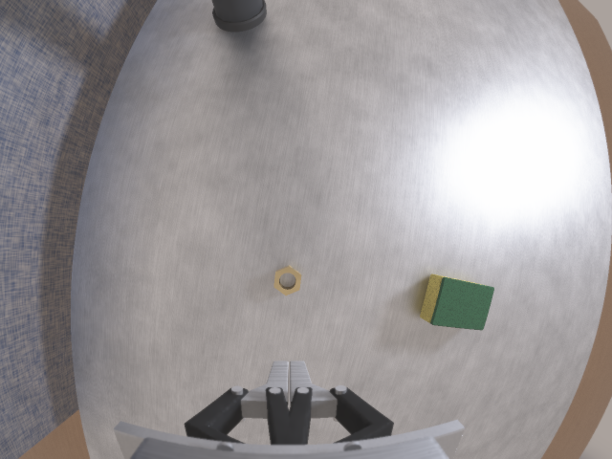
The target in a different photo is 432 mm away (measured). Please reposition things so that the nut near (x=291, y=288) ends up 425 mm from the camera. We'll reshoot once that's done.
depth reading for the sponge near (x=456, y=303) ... 321 mm
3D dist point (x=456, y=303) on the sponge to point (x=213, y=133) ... 403 mm
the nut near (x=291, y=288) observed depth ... 331 mm
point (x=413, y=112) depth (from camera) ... 365 mm
